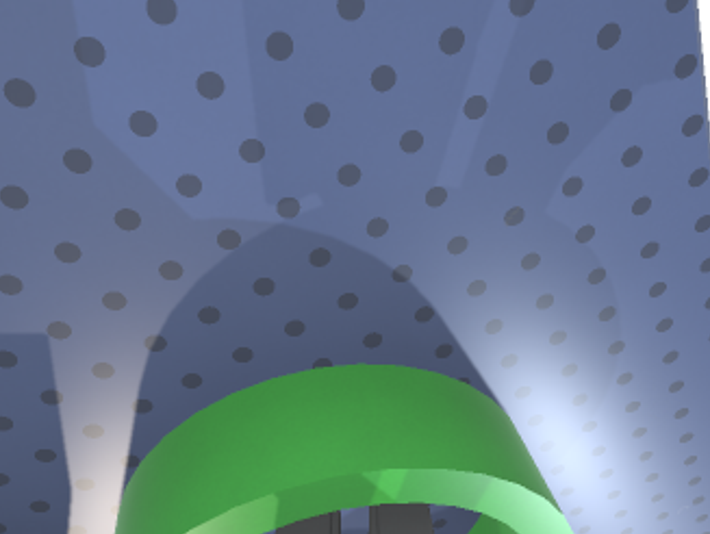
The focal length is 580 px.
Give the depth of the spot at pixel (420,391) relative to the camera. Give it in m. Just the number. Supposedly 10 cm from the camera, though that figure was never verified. 0.106
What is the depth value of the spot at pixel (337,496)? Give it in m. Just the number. 0.089
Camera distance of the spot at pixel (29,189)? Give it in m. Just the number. 0.079
